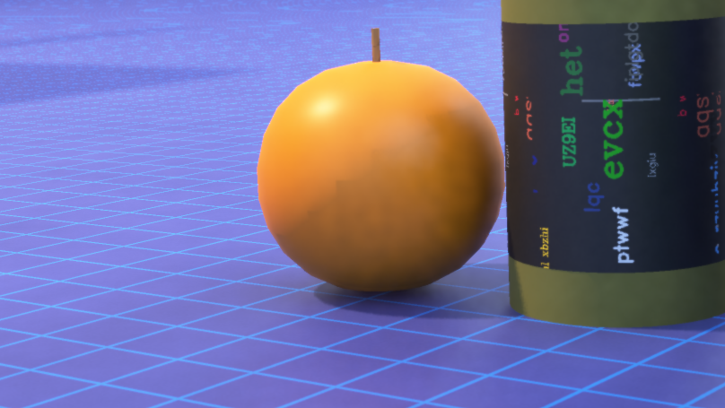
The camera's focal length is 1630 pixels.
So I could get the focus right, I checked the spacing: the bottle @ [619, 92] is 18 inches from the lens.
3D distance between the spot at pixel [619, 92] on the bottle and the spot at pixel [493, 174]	3 inches
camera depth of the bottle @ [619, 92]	18 inches
